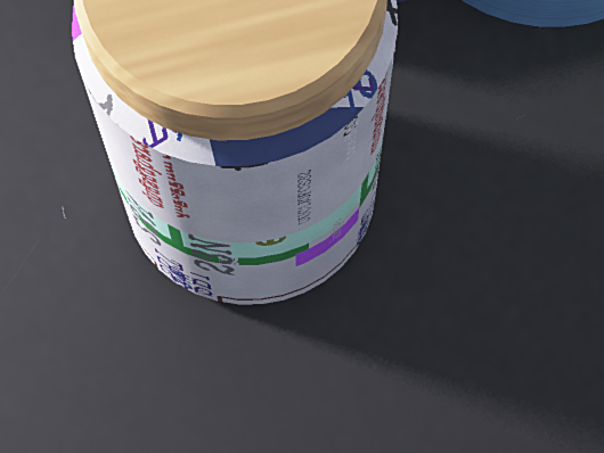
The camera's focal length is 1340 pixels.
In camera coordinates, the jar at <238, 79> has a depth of 28 cm.
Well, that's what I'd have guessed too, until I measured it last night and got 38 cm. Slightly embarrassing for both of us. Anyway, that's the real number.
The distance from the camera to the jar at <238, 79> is 38 cm.
